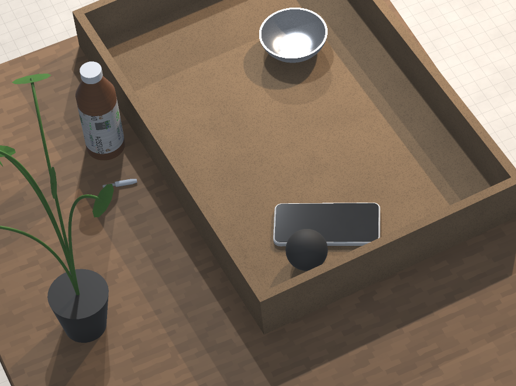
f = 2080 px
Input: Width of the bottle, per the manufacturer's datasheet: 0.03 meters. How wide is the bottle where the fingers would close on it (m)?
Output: 0.03 meters
